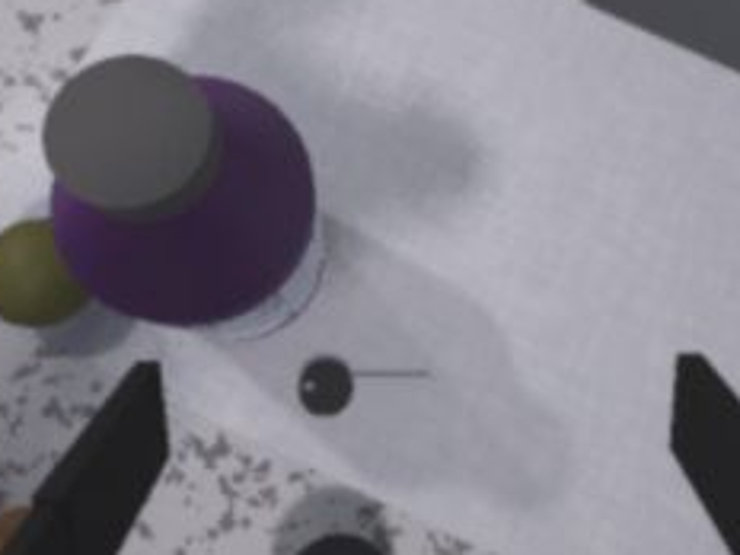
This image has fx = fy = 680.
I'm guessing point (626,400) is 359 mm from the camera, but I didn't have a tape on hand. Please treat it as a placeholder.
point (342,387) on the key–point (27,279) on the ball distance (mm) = 118
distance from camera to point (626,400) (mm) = 280
